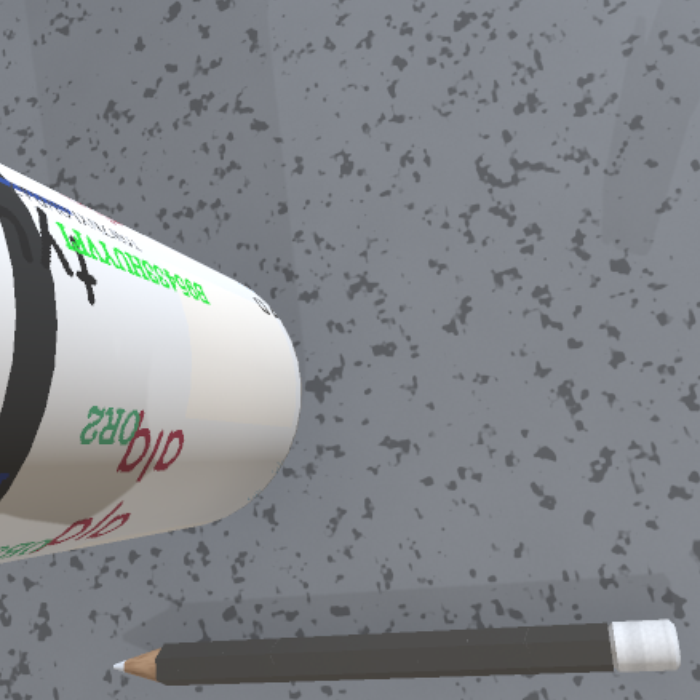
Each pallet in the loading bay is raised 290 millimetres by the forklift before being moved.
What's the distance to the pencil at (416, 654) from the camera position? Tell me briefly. The depth of the pencil at (416, 654) is 165 millimetres.
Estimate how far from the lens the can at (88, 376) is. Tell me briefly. Seen from the camera, the can at (88, 376) lies at a depth of 107 millimetres.
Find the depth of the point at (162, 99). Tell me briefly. The point at (162, 99) has a depth from the camera of 215 millimetres.
